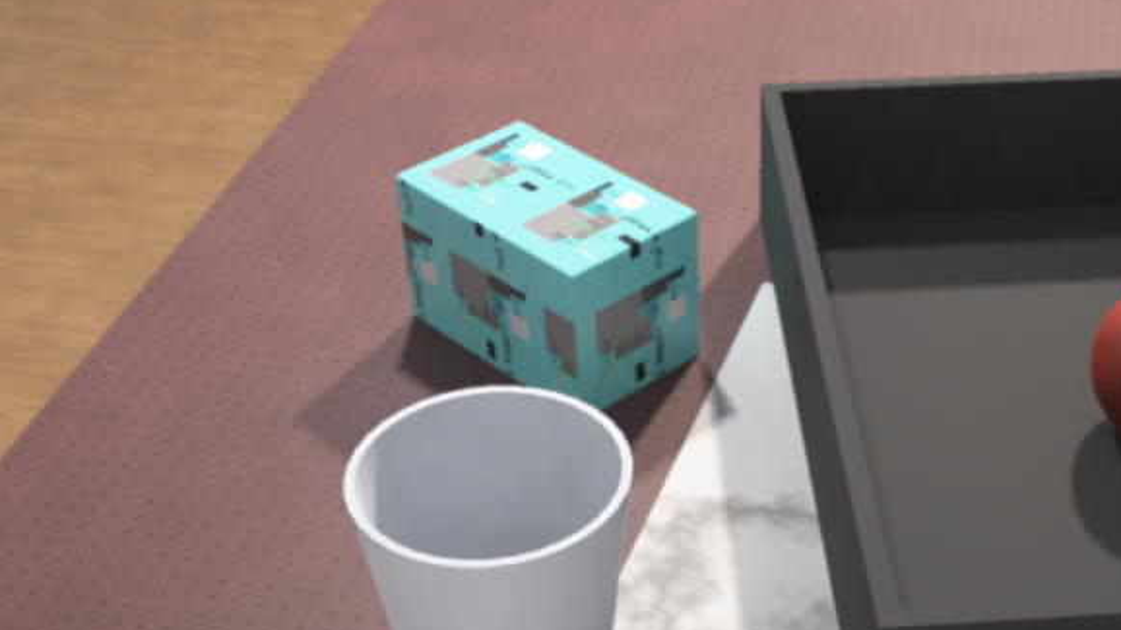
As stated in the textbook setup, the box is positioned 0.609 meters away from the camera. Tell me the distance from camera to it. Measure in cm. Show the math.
Depth = 60.9 cm (your figure)
So the depth is 60.9 cm.
